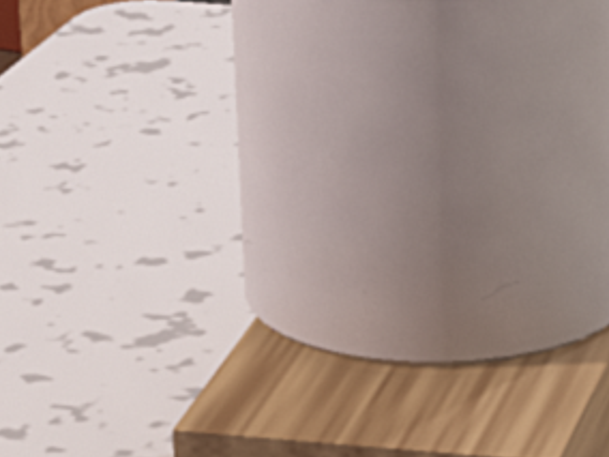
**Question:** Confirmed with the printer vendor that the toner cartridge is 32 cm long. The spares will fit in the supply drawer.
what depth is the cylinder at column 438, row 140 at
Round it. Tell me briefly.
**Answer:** Roughly 55 cm from the viewpoint.

